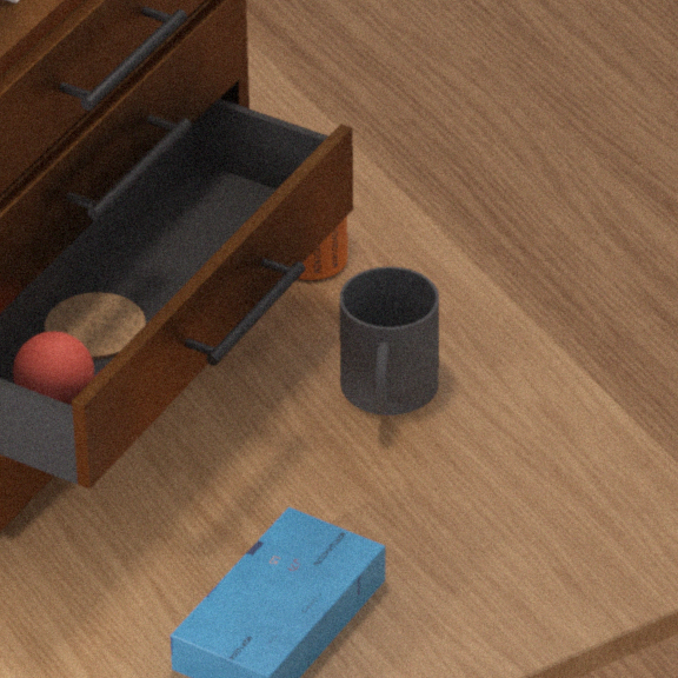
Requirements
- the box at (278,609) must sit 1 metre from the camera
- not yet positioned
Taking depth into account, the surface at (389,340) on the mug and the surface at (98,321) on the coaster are 0.25 metres apart.
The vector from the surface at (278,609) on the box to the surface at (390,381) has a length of 0.3 metres.
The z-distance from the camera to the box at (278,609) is 3.2 metres.
